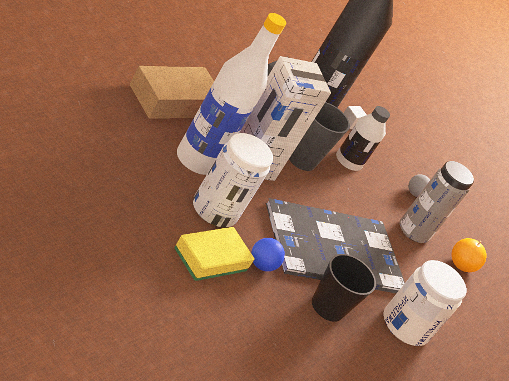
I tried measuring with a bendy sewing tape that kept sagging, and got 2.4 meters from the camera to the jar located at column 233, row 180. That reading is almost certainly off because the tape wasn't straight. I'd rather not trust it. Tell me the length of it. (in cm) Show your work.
Distance ≈ 170.8 cm
Edges: (206, 221), (258, 138)
Size in pixels = √((258 − 206)² + (221 − 138)²) = 98 px
Focal length ≈ 1100 px
True size = distance × size in pixels ÷ focal length = 170.8 × 98 ÷ 1100 = 15.2 cm
